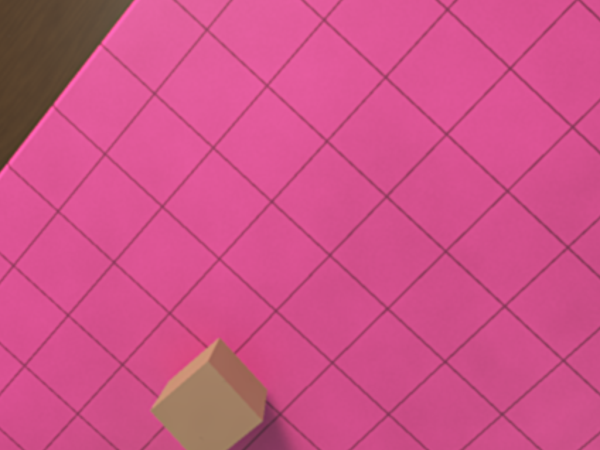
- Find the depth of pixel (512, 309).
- 6.7 inches
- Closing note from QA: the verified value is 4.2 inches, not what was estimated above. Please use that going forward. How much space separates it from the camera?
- 4.2 inches
